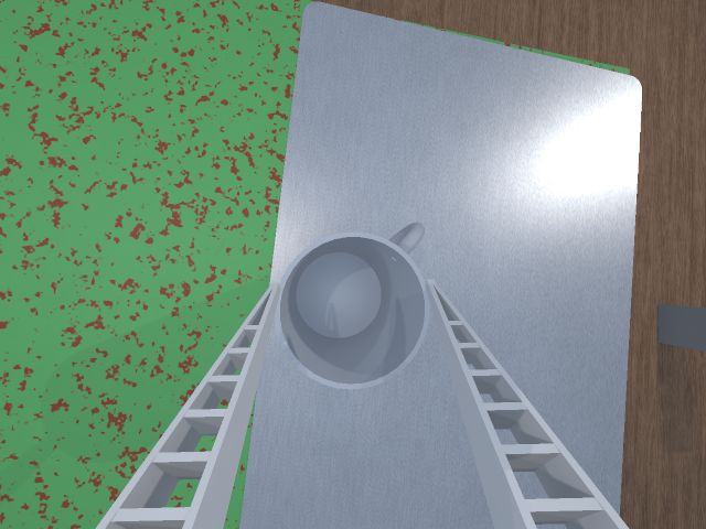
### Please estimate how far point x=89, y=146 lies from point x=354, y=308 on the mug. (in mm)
282 mm

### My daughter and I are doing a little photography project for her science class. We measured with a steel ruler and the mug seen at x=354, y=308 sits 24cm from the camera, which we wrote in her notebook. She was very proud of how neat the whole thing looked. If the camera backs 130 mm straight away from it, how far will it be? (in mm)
370 mm

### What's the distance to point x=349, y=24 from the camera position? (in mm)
253 mm

